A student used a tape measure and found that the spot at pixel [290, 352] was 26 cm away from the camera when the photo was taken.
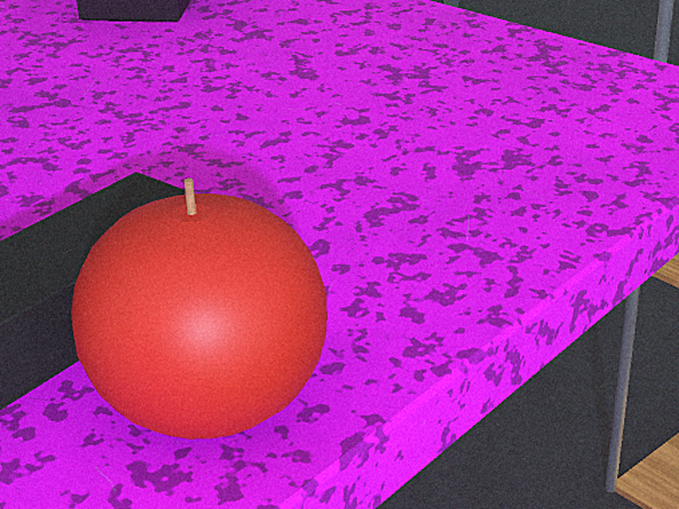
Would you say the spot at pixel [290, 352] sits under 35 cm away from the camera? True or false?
True
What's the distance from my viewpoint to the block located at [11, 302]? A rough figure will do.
29 cm
